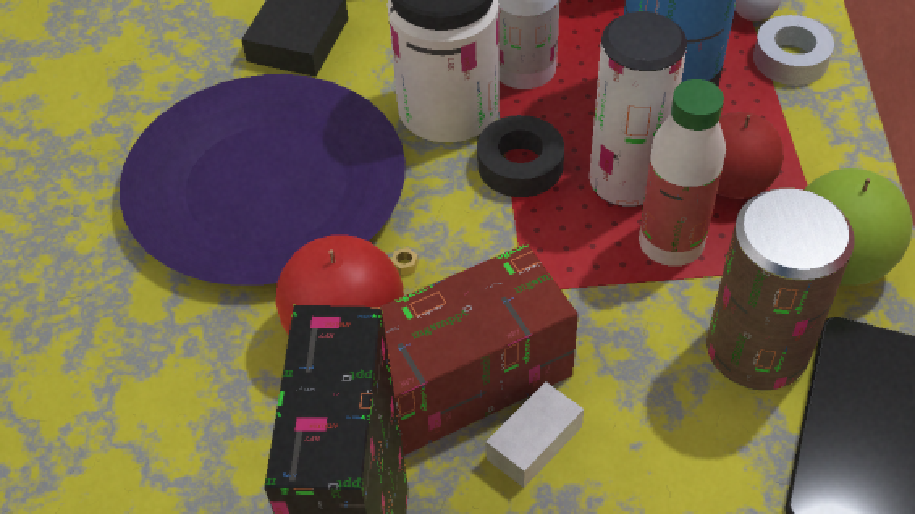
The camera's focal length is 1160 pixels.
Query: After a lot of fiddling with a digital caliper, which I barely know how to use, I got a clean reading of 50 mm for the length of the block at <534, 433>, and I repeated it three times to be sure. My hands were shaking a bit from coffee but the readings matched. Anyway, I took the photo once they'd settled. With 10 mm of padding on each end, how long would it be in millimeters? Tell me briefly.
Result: That would be 70 mm.
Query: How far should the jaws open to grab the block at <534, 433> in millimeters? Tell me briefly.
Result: The width across the block at <534, 433> works out to 28 mm.
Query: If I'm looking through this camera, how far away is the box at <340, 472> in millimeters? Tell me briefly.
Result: Seen from the camera, the box at <340, 472> lies at a depth of 408 mm.
